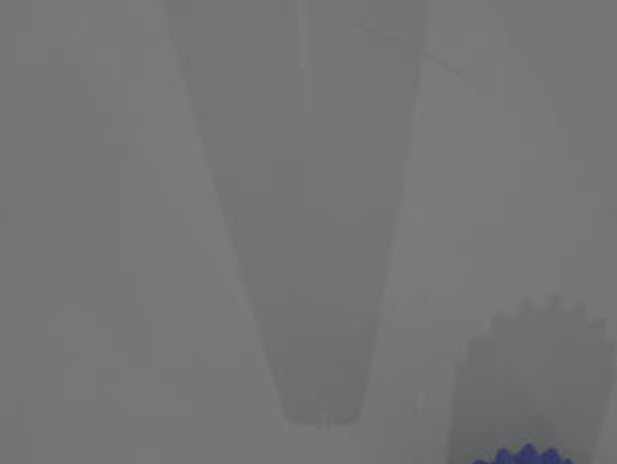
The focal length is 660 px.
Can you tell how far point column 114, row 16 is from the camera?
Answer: 0.115 metres
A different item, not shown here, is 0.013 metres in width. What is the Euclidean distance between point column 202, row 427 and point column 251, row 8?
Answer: 0.086 metres
